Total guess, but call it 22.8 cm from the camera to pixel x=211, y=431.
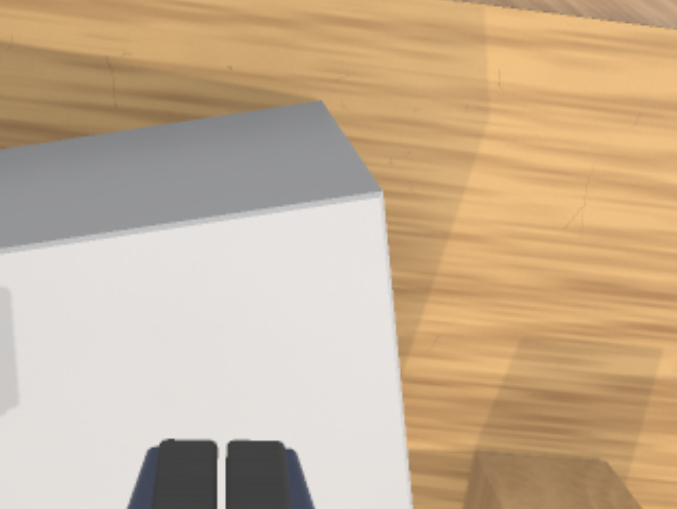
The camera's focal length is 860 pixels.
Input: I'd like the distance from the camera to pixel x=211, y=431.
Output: 16.3 cm
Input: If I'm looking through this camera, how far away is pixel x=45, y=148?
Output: 20.7 cm
